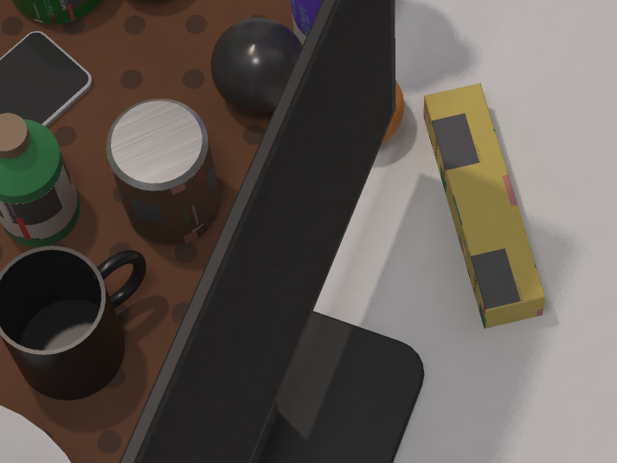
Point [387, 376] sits 1390 mm from the camera.
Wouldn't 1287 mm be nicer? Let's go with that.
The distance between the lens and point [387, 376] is 1390 mm.
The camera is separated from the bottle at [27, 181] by 1362 mm.
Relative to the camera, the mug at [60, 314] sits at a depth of 1428 mm.
